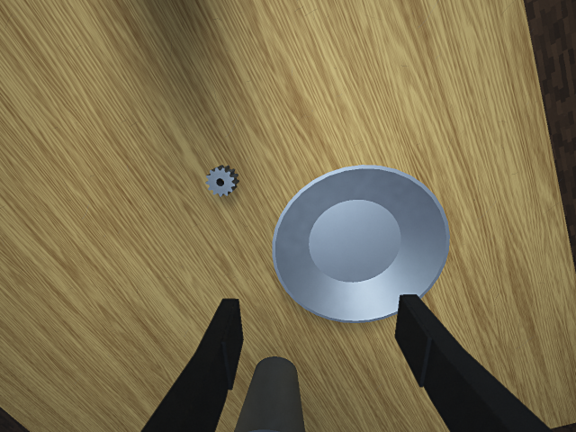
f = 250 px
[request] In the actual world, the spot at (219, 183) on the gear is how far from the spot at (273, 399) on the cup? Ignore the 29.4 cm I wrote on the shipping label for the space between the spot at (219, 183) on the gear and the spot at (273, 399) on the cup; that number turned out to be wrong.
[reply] around 22.1 cm
